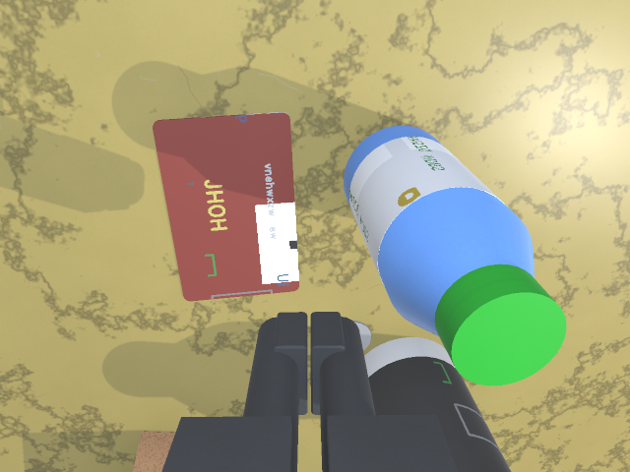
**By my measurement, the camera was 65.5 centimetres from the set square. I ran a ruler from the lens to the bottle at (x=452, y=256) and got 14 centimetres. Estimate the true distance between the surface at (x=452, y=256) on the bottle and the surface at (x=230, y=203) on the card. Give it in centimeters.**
11 centimetres.

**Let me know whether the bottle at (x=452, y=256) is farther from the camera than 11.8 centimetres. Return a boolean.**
True

